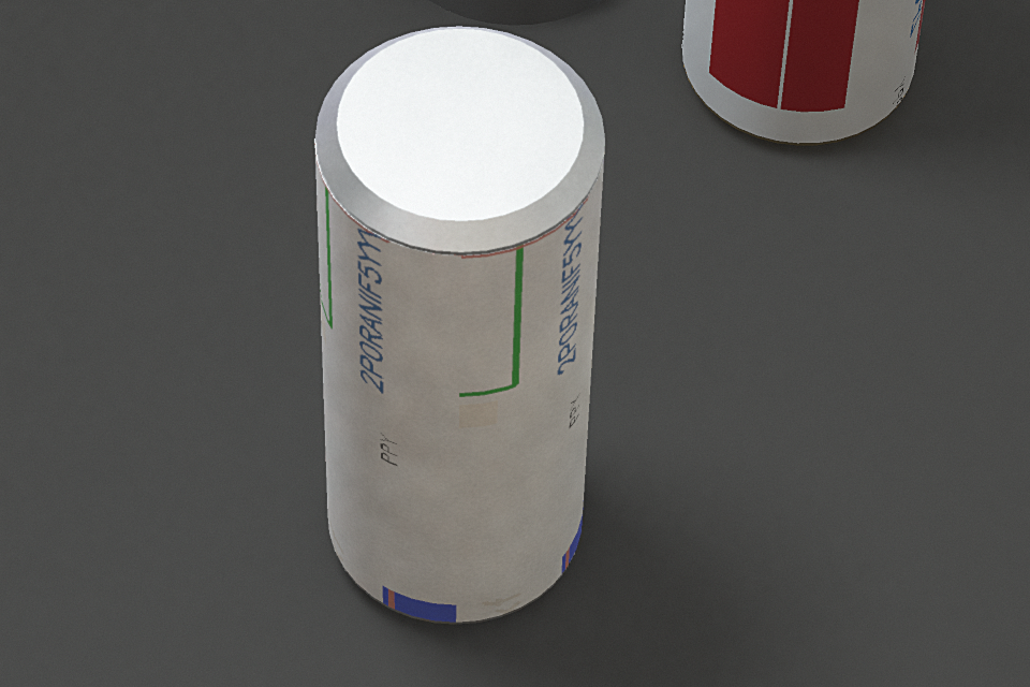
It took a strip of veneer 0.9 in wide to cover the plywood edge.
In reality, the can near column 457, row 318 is 2 in wide.
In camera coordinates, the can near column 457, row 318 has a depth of 28.5 in.
